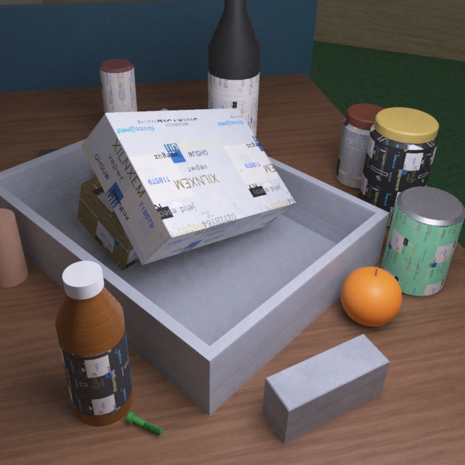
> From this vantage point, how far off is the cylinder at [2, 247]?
600 millimeters
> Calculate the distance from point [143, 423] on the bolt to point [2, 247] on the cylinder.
254 millimeters
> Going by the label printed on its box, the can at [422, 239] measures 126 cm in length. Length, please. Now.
I think there's been a mix-up: it looks like 126 millimeters, not 126 cm.
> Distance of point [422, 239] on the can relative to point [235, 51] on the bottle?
359 millimeters
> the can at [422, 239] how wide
71 millimeters
